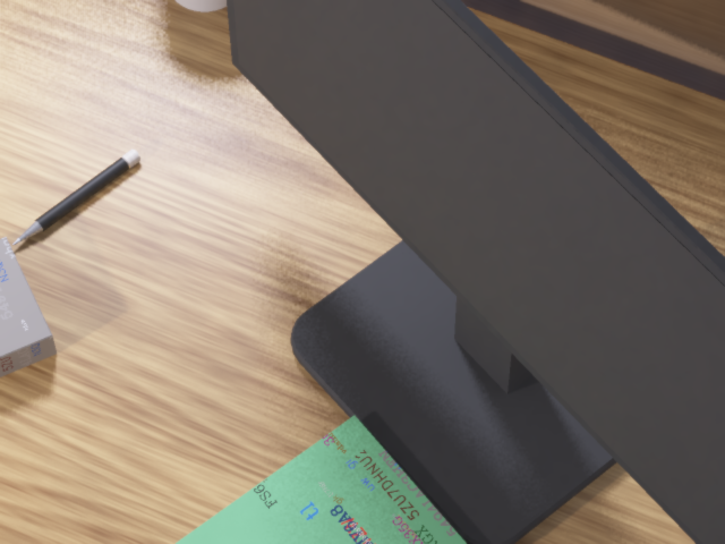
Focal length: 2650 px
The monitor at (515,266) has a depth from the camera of 5.3 feet.
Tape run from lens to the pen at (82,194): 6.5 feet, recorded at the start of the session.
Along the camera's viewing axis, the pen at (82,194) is 6.5 feet out.
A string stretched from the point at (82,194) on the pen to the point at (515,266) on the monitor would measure 1.4 feet.
